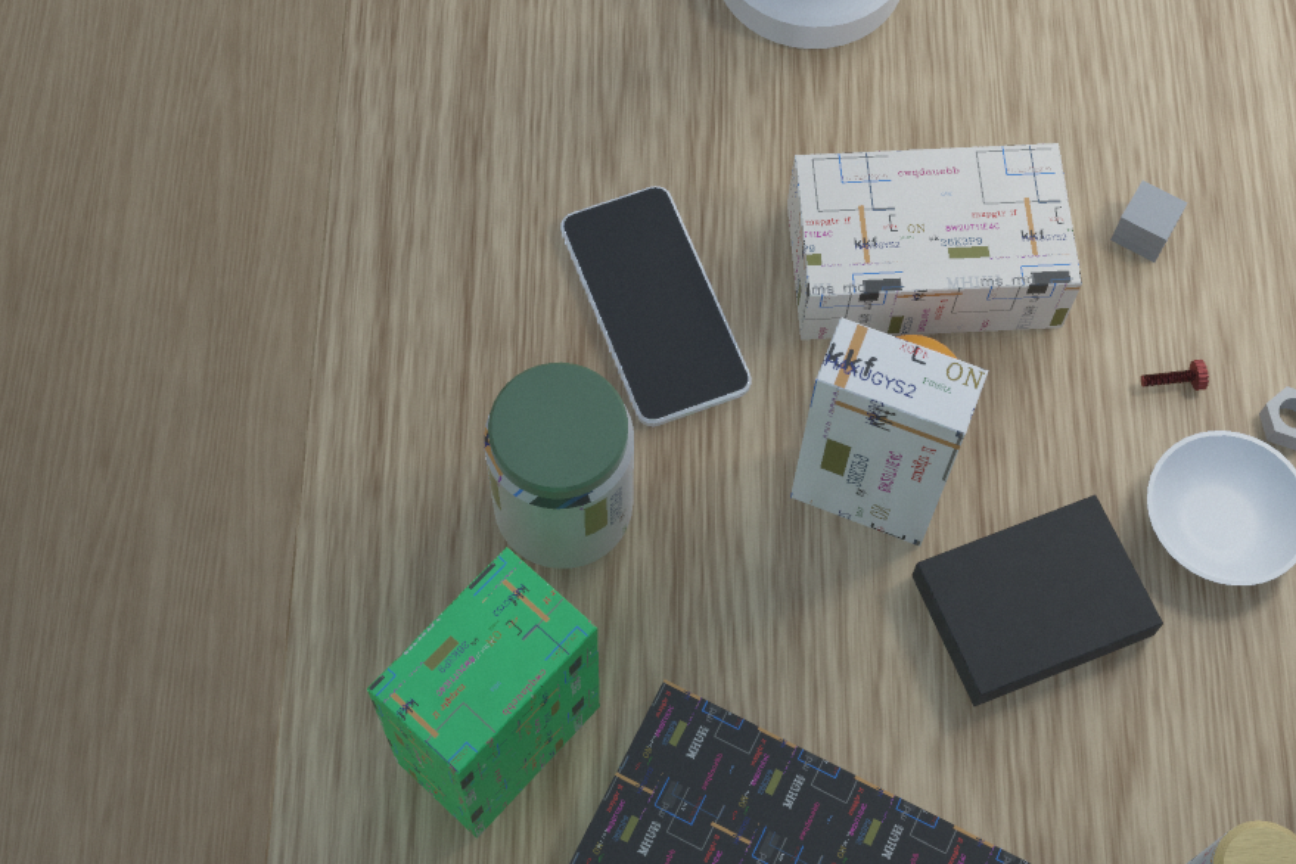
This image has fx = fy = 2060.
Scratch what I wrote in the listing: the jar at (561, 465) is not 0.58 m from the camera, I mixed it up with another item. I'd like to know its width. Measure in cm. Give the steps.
Distance from the camera: about 116.2 cm
Edge pixels: (487, 465), (633, 465)
Size in the image = 633 - 487 = 146 px
Real size = distance from the camera * size in the image / focal length = 116.2 * 146 / 2060 = 8.2 cm
